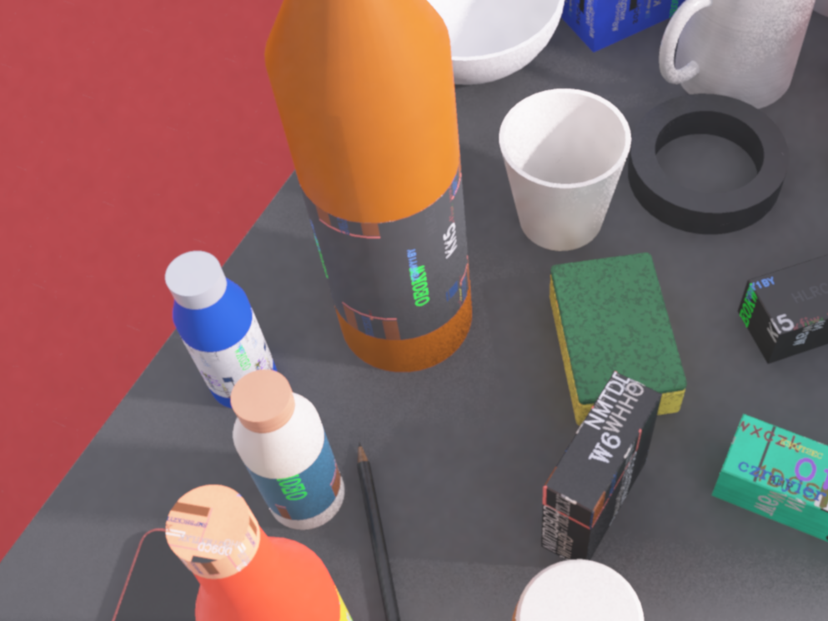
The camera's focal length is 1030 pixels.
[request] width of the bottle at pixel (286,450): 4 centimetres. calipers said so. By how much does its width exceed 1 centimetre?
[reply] 3 centimetres.
